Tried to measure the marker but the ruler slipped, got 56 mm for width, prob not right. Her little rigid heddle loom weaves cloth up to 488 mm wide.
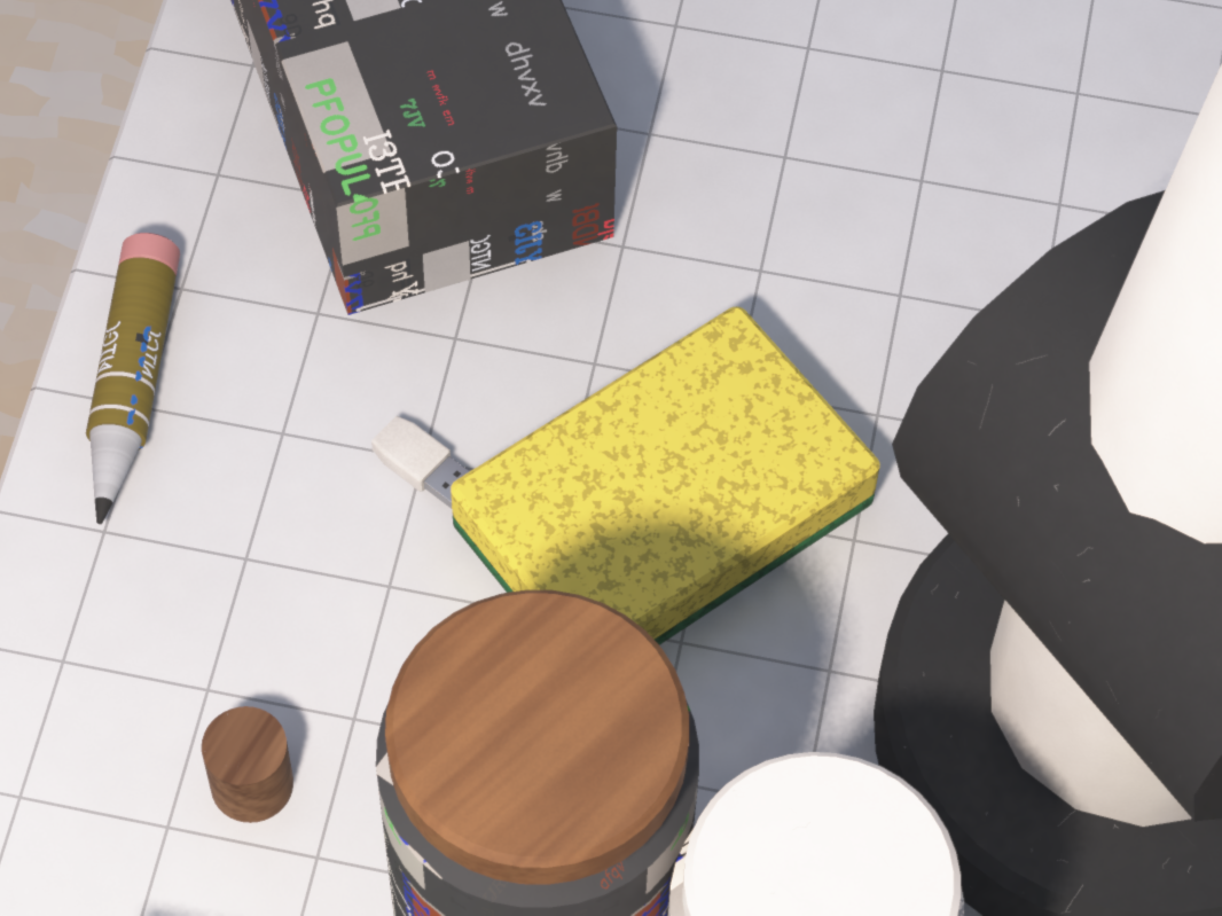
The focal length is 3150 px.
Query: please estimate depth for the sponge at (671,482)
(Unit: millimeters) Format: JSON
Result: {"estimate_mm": 945}
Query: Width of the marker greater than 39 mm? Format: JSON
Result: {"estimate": false}
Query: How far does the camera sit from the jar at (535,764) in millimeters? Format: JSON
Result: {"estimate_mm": 767}
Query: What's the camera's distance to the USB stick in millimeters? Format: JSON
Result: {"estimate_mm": 969}
